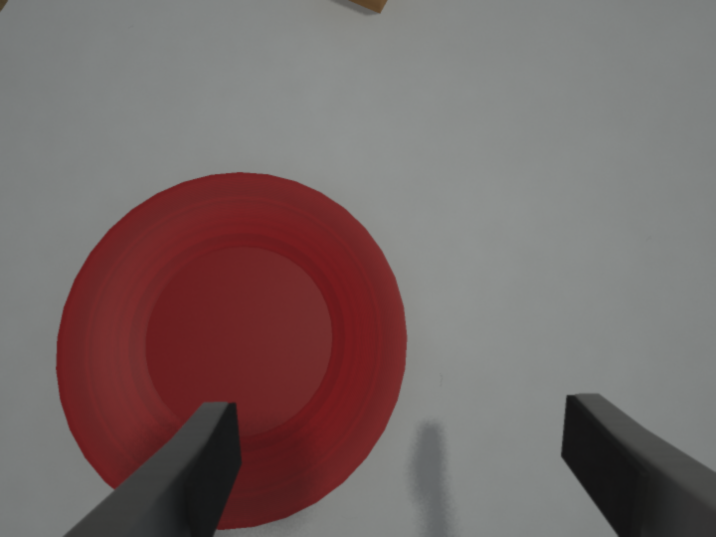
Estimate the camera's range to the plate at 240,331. 22.1 cm
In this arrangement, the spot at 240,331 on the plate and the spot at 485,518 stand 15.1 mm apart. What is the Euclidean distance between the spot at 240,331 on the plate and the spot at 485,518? Roughly 15.1 cm. The 15.1 mm figure must have the wrong number or unit.
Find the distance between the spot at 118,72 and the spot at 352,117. 14.1 cm
